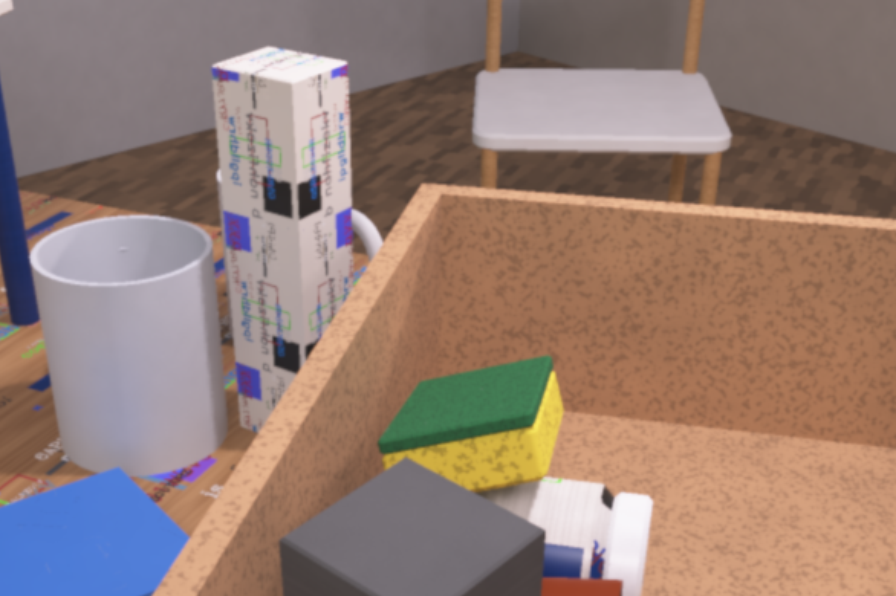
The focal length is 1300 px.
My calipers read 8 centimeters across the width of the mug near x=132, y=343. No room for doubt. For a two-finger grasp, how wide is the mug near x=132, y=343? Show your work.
Physical size ≈ 8.0 cm (from the question)
No estimate is needed, so the answer is 8.0 cm.
